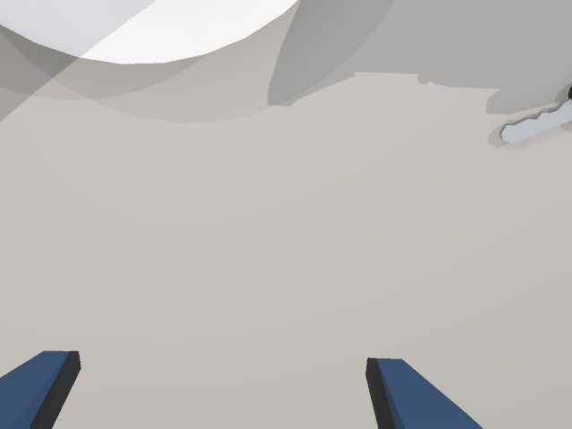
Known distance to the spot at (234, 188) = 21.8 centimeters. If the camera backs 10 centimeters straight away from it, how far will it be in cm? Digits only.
31.8
